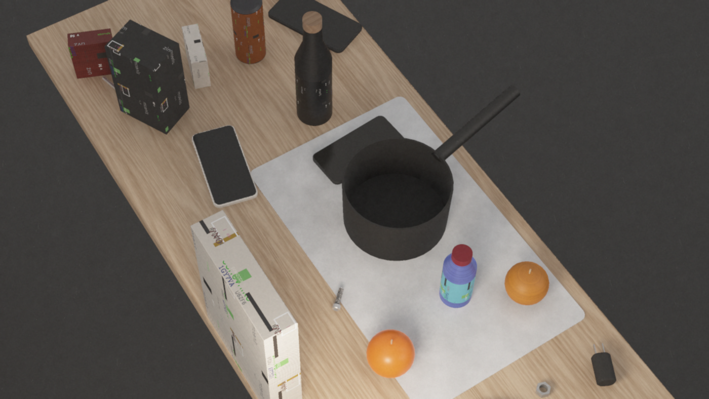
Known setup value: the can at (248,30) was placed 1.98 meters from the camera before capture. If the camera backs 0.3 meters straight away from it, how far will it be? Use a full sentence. That would be 2.28 meters.
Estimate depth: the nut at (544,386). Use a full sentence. In camera coordinates, the nut at (544,386) has a depth of 1.72 meters.
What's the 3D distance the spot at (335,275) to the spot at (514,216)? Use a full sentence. As the crow flies, the spot at (335,275) to the spot at (514,216) is 0.3 meters.
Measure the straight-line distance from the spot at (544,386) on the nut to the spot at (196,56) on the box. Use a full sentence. The distance from the spot at (544,386) on the nut to the spot at (196,56) on the box is 0.78 meters.
